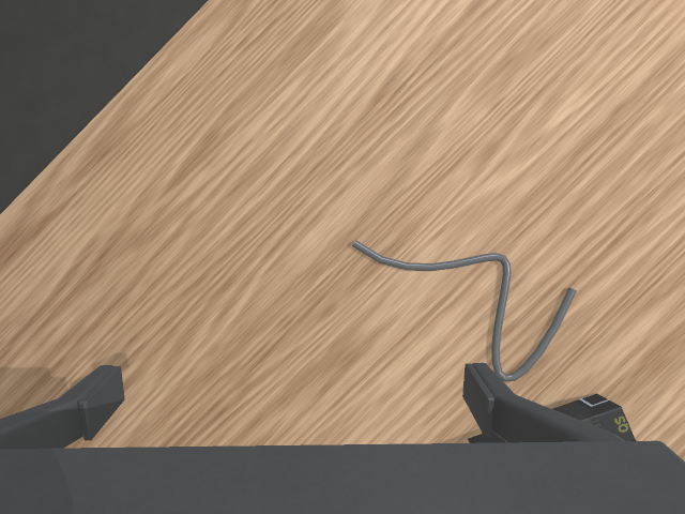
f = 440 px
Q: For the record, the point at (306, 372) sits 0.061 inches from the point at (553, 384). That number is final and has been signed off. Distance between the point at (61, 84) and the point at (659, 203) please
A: 55.1 inches
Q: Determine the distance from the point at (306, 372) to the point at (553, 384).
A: It looks closer to 7.8 inches, so I'd double-check that 0.061 inches.
